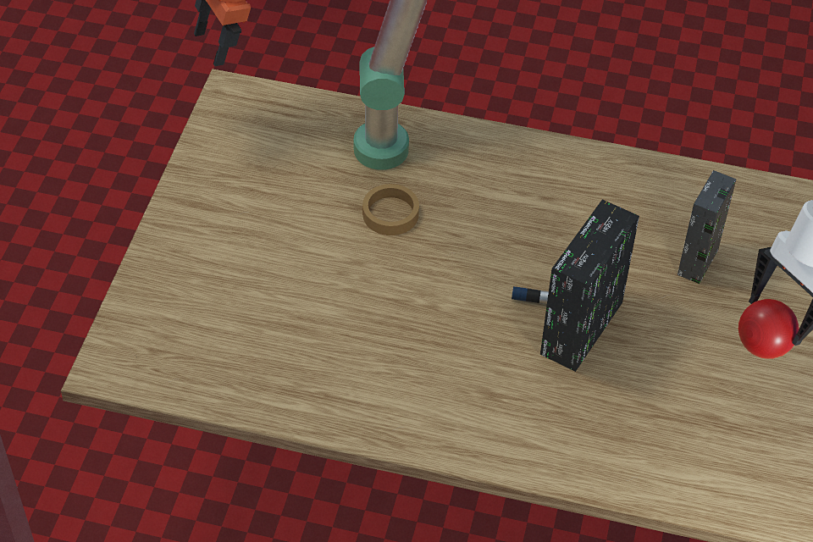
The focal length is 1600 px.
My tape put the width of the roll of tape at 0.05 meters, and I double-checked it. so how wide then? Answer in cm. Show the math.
True size ≈ 5.0 cm, as given
So the width is 5.0 cm.
